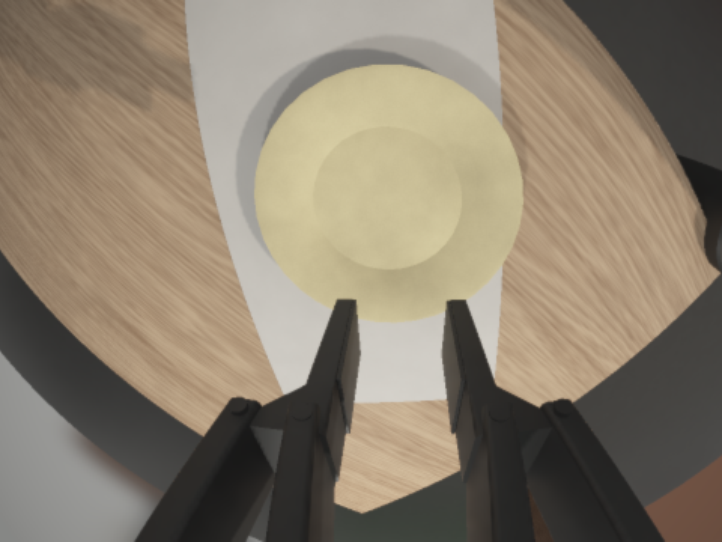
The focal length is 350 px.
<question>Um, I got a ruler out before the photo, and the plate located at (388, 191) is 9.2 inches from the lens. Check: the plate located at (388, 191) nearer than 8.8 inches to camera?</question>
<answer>No.</answer>
